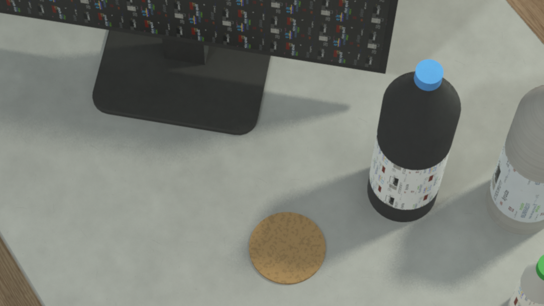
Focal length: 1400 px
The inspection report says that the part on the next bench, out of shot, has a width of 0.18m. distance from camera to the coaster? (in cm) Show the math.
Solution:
True size ≈ 9.4 cm
Edge pixels: (249, 248), (325, 248)
Size in the image = 325 − 249 = 76 px
Distance from the camera = focal length × true size / size in the image = 1400 × 9.4 / 76 = 173.2 cm
